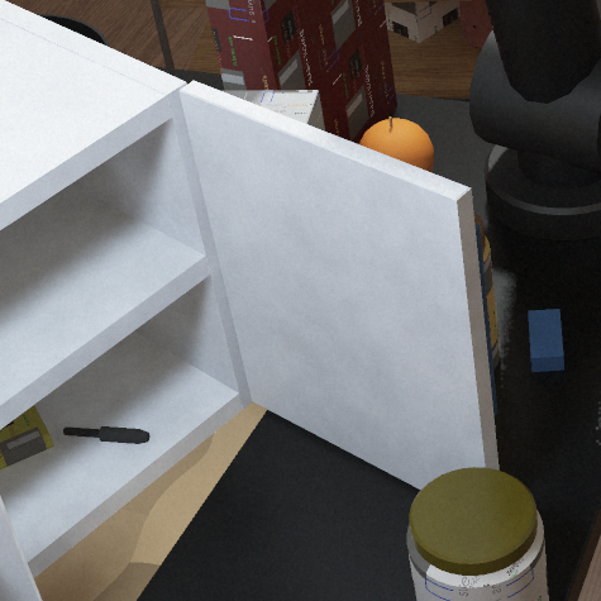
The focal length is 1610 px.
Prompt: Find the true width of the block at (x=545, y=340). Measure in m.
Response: 0.023 meters.

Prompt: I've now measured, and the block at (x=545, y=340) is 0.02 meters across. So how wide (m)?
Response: 0.02 meters.

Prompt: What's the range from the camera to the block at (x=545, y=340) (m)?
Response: 1.066 meters.

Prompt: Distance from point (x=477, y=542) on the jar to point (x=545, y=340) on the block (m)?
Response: 0.246 meters.

